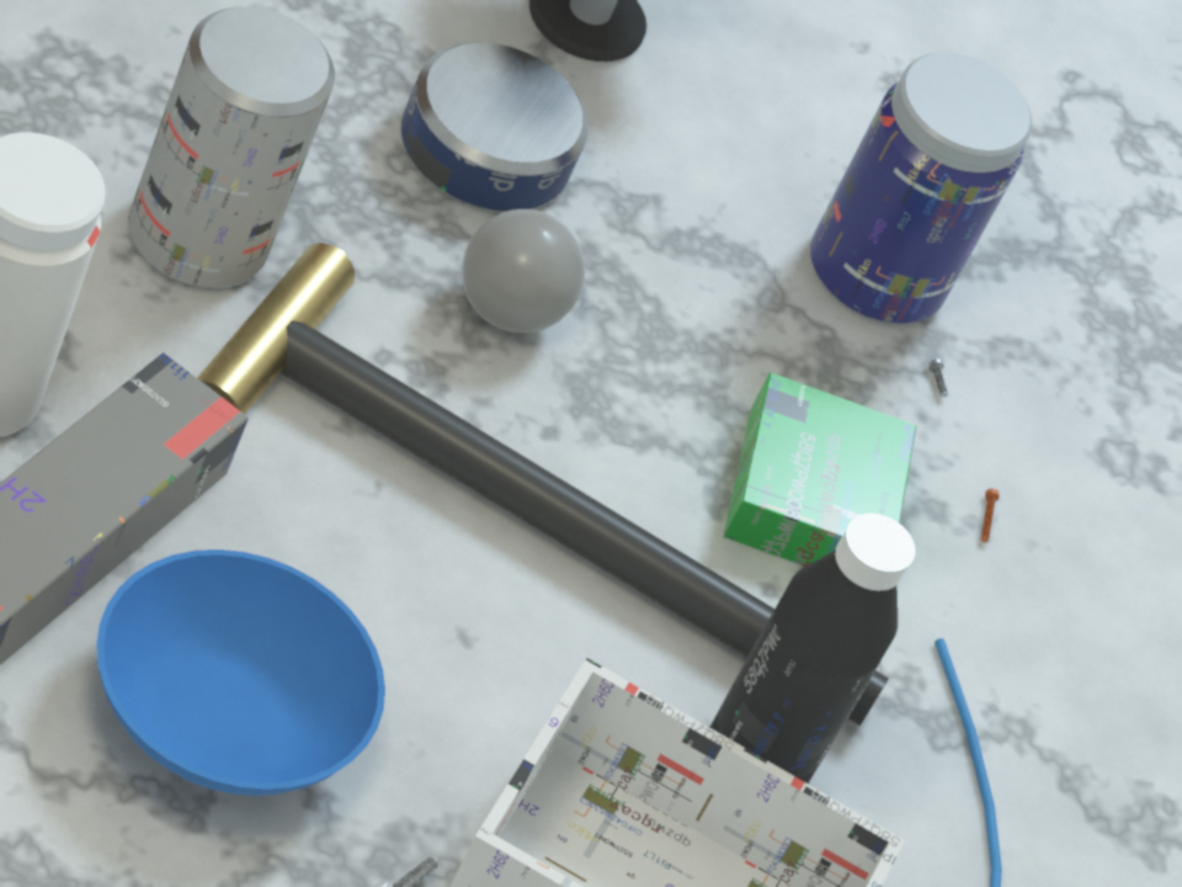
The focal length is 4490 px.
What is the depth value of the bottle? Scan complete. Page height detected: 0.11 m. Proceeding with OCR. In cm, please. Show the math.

True size: about 4.9 cm
Endpoints: (775, 609), (877, 667)
Apparent size = sqrt((877 - 775)^2 + (667 - 609)^2) = 117 px
Distance from the camera = focal length * true size / apparent size = 4490 * 4.9 / 117 = 188.0 cm
